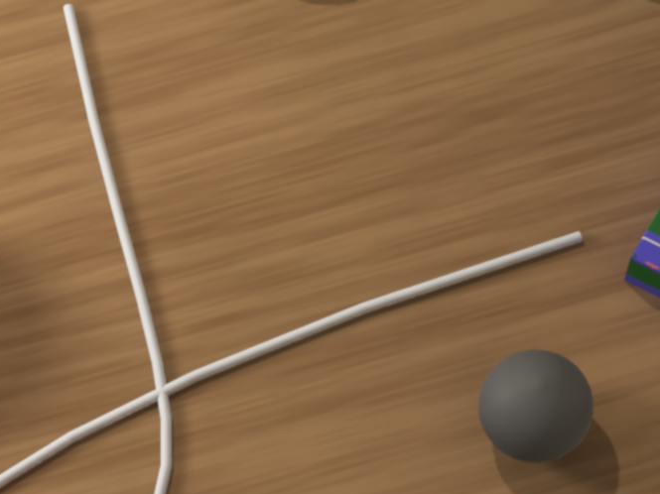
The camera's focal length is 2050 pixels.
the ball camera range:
75.2cm
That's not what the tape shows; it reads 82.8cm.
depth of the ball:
82.8cm
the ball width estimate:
4.6cm
